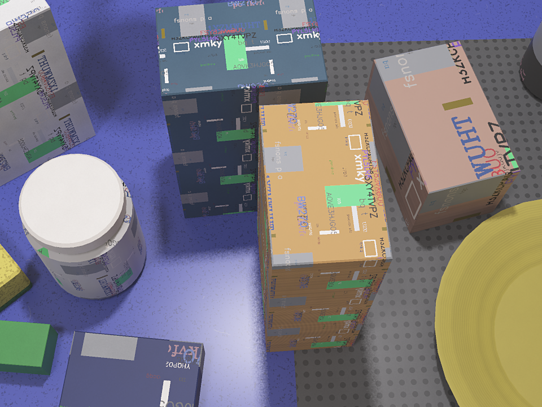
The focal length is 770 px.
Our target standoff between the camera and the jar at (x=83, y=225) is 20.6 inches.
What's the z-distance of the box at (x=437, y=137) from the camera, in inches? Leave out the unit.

21.6

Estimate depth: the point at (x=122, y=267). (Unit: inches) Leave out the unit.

20.9

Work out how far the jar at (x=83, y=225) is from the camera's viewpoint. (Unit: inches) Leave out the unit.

18.9

